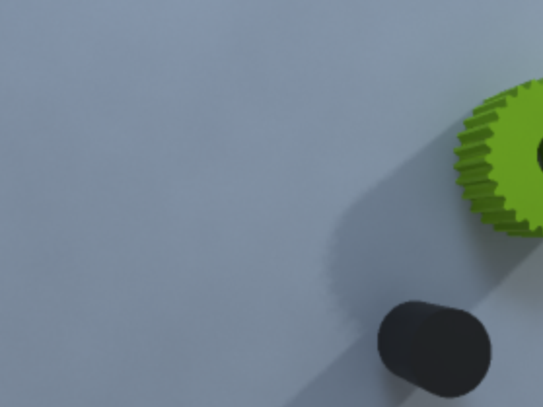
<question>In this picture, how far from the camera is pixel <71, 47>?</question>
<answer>18 centimetres or so.</answer>
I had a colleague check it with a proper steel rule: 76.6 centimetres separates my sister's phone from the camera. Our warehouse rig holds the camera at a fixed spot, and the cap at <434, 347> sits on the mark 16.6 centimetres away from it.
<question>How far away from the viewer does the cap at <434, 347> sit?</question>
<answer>16.6 centimetres, going by the figure you gave.</answer>
